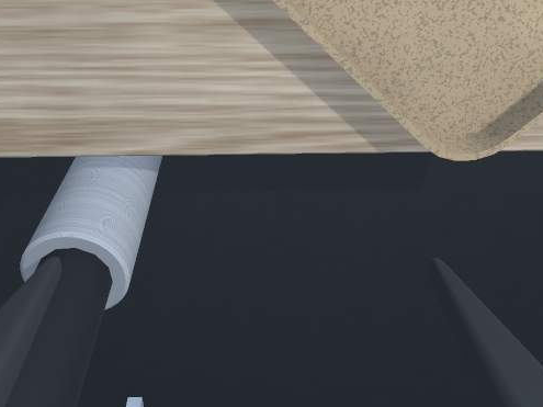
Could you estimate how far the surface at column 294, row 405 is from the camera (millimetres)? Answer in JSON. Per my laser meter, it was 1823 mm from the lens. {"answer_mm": 1823}
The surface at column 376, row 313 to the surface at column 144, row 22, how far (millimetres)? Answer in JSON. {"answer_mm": 1364}
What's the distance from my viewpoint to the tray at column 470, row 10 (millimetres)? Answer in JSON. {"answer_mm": 378}
